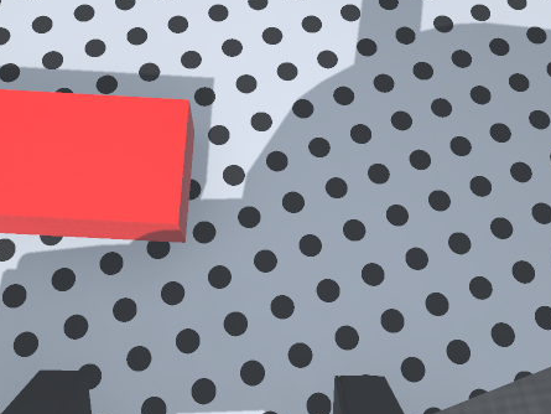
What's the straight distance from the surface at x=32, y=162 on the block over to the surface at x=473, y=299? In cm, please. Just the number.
9.4

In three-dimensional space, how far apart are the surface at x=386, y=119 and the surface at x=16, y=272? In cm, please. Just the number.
8.8

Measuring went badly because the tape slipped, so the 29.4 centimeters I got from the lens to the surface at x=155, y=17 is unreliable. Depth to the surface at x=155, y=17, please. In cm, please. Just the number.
13.2

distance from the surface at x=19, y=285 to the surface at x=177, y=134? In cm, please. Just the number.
4.6

